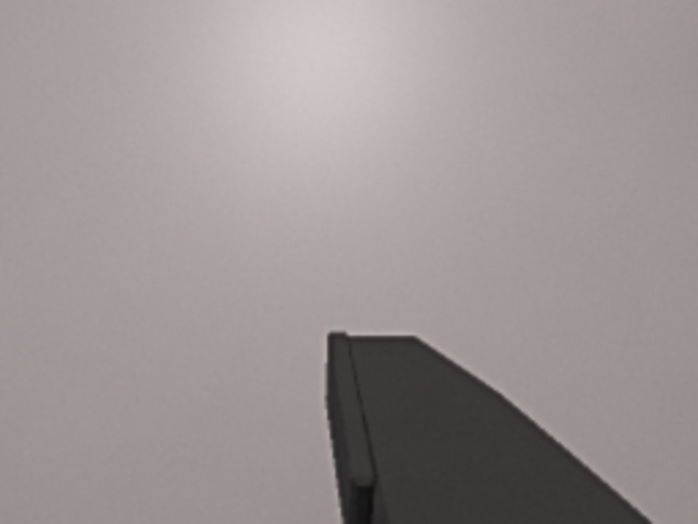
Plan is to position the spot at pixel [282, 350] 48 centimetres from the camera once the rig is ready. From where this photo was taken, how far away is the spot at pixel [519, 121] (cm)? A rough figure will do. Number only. 15
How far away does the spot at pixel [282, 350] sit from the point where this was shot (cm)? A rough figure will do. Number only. 13
